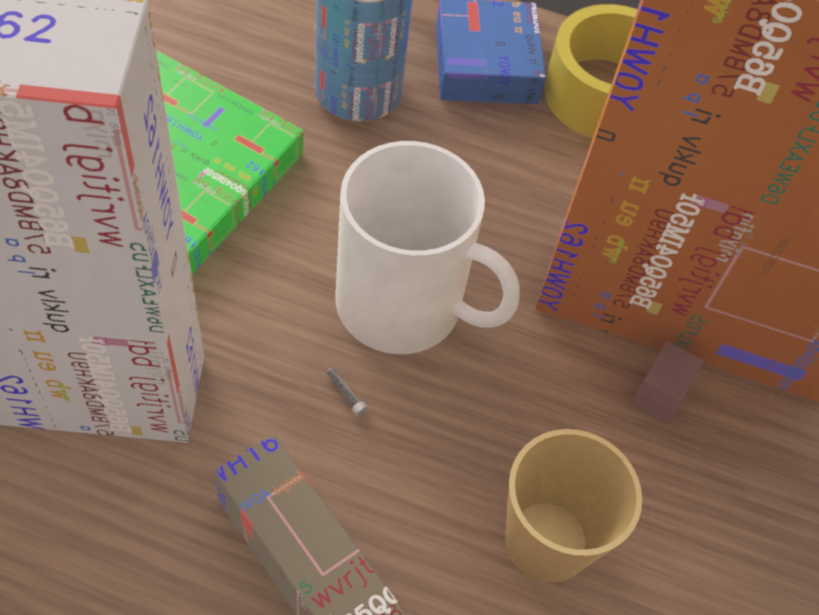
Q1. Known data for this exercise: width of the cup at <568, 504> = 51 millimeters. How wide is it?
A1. 51 millimeters.

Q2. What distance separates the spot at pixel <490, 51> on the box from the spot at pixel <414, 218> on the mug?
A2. 130 millimeters.

